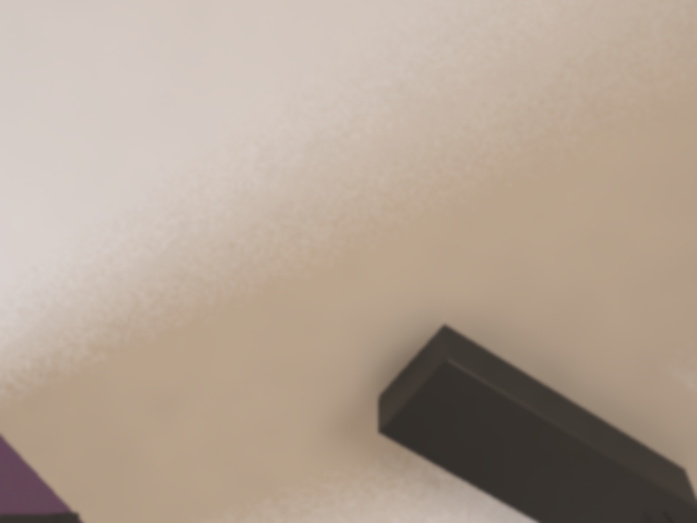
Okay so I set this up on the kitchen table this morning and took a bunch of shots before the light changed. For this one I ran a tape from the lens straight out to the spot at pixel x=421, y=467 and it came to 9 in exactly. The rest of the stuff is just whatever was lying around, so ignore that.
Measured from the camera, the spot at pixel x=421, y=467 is 9 in away.
